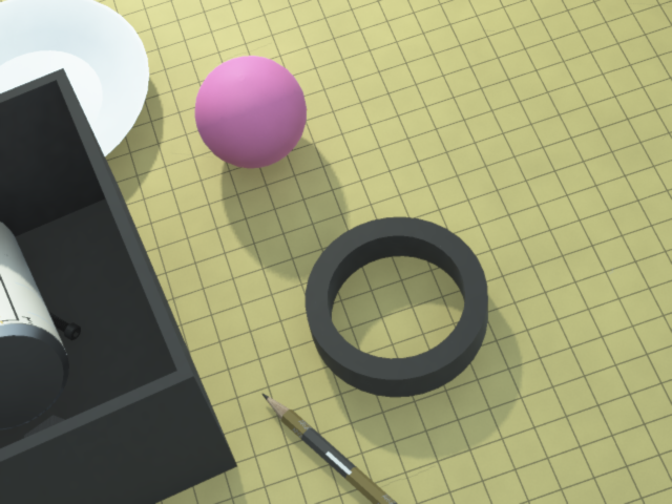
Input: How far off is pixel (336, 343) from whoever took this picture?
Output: 70 centimeters
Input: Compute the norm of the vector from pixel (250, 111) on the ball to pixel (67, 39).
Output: 18 centimeters
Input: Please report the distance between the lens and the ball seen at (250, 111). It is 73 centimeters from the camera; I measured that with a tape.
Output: 73 centimeters
